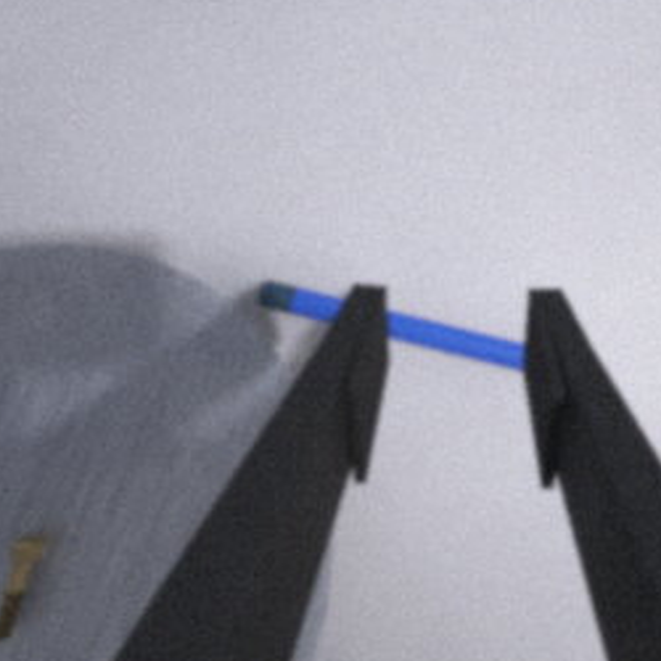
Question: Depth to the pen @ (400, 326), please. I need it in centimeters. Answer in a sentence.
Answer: Along the camera's viewing axis, the pen @ (400, 326) is 20.6 centimeters out.

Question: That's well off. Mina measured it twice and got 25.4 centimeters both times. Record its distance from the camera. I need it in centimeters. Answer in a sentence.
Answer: The camera sees the pen @ (400, 326) at a depth of 25.4 centimeters.

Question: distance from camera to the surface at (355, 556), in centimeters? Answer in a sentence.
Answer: The surface at (355, 556) sits 27.3 centimeters from the camera.

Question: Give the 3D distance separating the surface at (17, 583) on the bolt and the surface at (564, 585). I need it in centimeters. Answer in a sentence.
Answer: The direct distance between the surface at (17, 583) on the bolt and the surface at (564, 585) works out to 23.6 centimeters.

